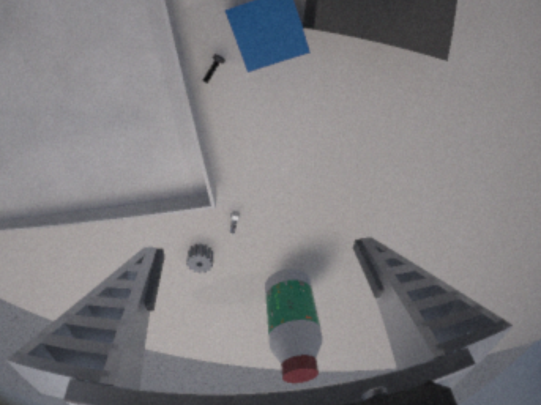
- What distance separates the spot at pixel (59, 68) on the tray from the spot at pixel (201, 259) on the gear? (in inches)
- 7.8 in
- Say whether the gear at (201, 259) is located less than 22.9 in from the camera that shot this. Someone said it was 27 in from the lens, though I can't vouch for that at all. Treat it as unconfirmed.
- yes
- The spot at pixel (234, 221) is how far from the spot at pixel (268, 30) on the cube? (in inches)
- 6.2 in
